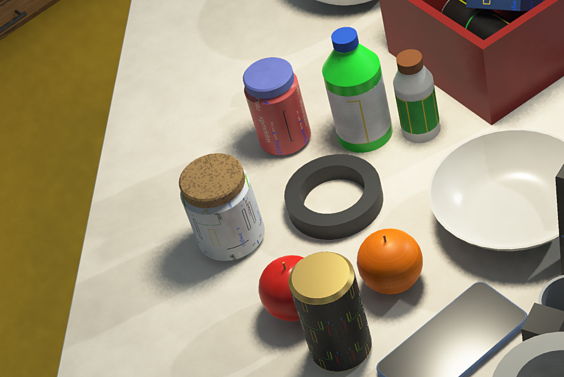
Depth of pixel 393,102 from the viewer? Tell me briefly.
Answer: Pixel 393,102 has a depth from the camera of 153 cm.
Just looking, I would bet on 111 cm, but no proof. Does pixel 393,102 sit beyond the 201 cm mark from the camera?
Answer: no
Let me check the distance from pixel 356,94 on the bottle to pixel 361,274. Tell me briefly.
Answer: The Euclidean distance from pixel 356,94 on the bottle to pixel 361,274 measures 23 cm.
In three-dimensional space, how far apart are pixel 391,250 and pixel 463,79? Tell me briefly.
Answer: A string stretched from pixel 391,250 to pixel 463,79 would measure 29 cm.
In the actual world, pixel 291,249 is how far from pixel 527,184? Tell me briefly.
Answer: As the crow flies, pixel 291,249 to pixel 527,184 is 28 cm.
